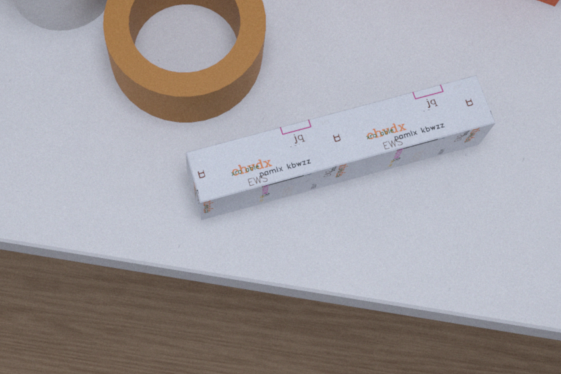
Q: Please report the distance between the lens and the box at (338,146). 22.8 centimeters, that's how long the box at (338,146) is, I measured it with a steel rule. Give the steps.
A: Physical size ≈ 22.8 cm (as stated)
Edges: (191, 186), (488, 106)
Size in the image = √((488 - 191)² + (186 - 106)²) = 308 px
Focal length ≈ 980 px
Depth = focal length × physical size / size in the image = 980 × 22.8 / 308 = 72.5 cm
